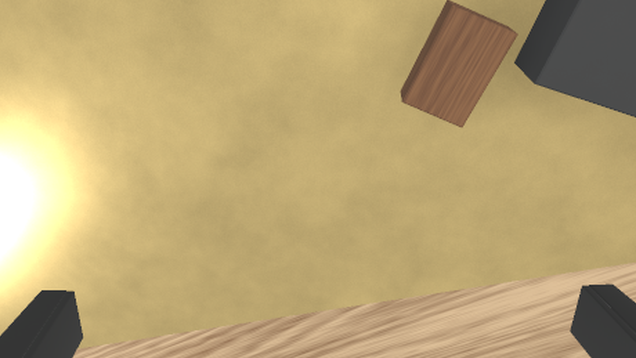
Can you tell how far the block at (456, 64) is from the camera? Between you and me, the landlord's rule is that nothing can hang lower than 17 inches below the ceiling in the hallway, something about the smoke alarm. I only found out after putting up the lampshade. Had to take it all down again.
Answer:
10.7 inches
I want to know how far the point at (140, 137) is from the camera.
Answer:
13 inches
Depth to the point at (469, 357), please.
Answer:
15.1 inches
